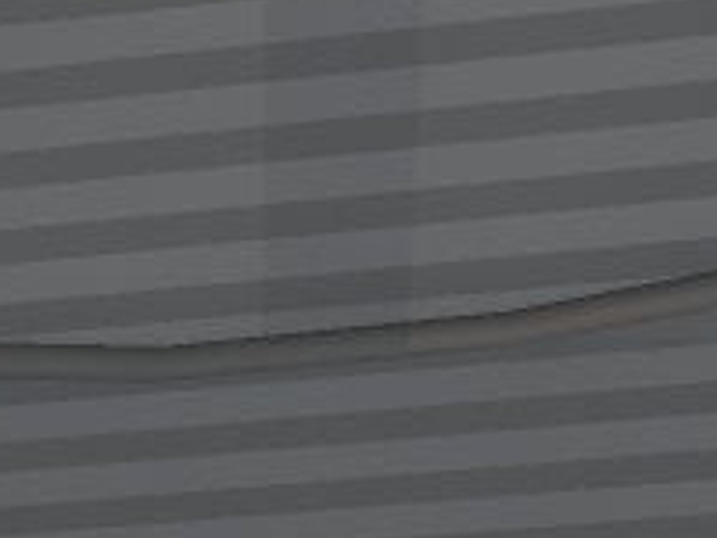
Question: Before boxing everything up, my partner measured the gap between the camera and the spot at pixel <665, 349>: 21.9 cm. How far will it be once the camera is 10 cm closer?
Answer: It works out to 11.9 cm.

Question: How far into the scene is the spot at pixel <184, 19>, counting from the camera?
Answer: The spot at pixel <184, 19> has a depth from the camera of 19.4 cm.

